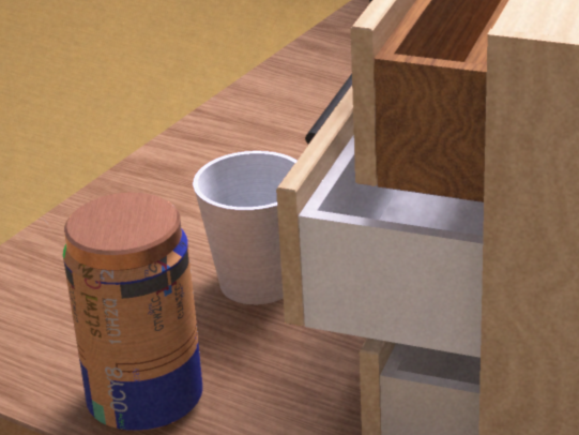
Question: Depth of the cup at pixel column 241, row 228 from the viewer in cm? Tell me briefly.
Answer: Depth: 103.4 cm.

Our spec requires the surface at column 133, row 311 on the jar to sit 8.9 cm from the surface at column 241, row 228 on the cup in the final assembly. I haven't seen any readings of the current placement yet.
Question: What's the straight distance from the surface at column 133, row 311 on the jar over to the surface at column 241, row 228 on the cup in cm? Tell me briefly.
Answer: approx 15.1 cm

